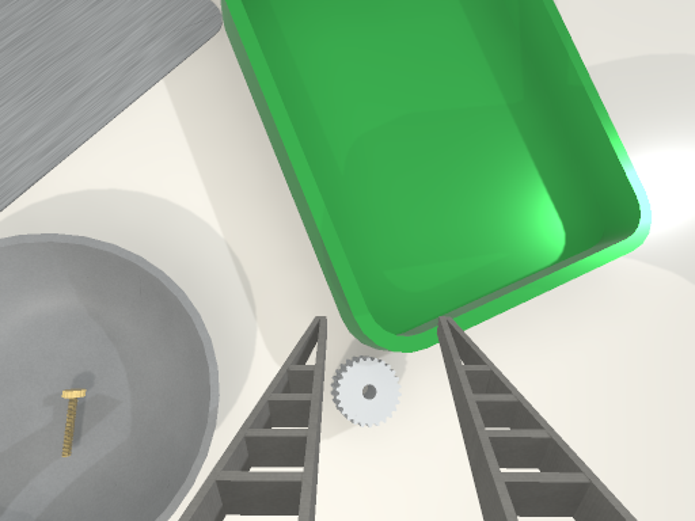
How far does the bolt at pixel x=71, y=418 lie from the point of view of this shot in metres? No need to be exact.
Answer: 0.15m.
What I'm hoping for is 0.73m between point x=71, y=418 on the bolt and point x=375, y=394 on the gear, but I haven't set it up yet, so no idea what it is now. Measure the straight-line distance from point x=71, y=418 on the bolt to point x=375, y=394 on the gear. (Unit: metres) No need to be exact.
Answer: 0.11m.
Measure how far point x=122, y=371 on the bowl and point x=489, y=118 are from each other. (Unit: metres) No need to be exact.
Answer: 0.21m.
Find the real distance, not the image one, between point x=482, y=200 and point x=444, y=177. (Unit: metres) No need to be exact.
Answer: 0.02m.
